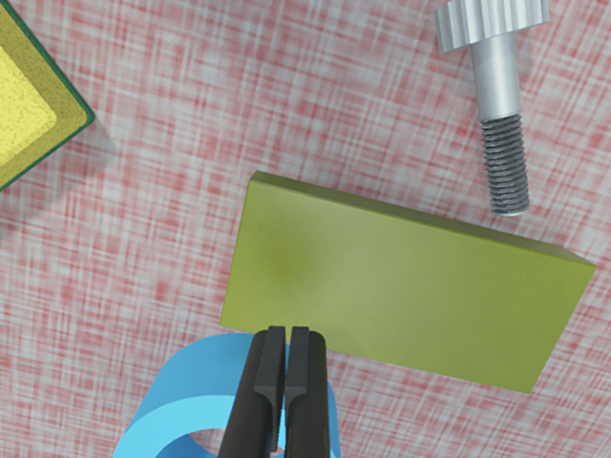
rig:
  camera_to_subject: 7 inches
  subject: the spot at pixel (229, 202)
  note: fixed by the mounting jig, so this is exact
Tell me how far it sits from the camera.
7 inches
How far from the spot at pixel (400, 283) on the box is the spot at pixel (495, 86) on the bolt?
about 3.3 inches
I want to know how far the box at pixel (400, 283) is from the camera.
about 6.4 inches
